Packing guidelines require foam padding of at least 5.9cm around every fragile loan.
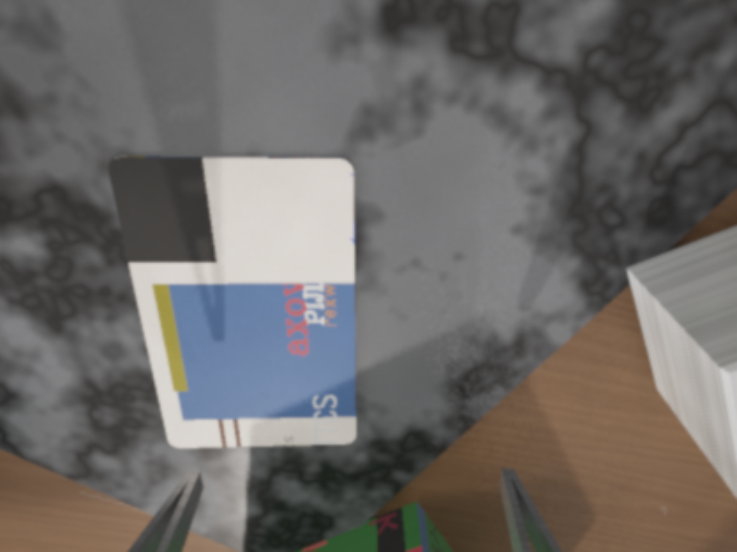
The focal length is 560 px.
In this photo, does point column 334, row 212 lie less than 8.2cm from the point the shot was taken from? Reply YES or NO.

NO.

